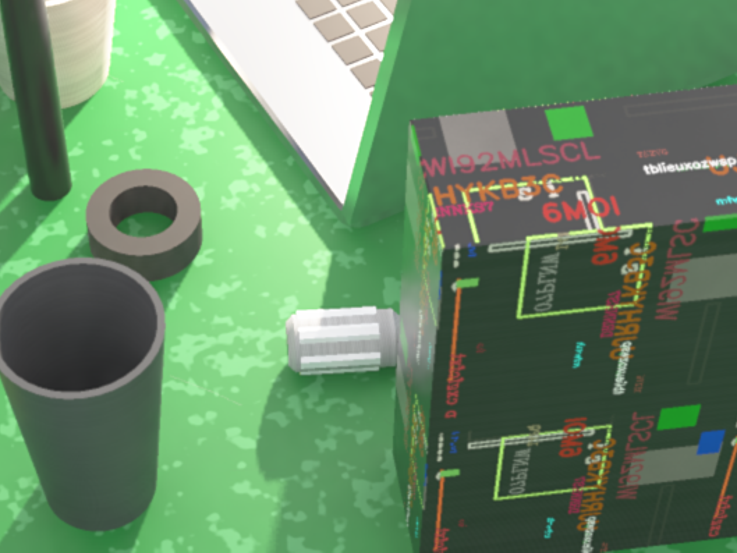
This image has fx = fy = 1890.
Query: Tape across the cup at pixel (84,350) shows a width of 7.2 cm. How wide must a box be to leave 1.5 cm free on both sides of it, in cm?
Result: 10.2
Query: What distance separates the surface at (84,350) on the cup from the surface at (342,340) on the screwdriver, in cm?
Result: 14
